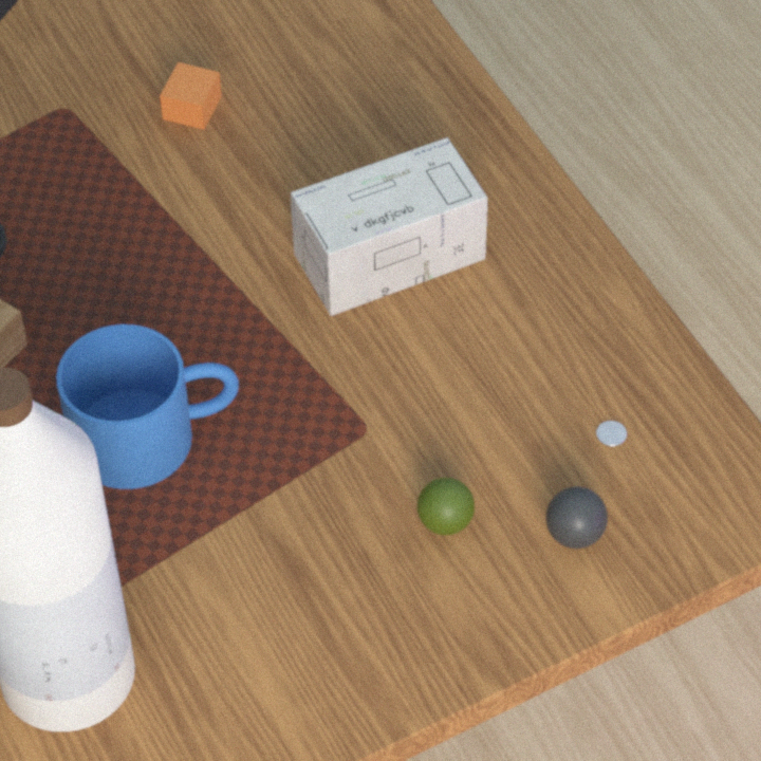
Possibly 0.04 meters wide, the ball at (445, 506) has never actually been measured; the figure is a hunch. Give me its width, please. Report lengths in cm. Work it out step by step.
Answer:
Depth ≈ 160.3 cm
Edge pixels: (418, 506), (474, 506)
Span in the image = 474 - 418 = 56 px
Focal length ≈ 2360 px
Physical span = depth · span in the image / focal length = 160.3 · 56 / 2360 = 3.8 cm
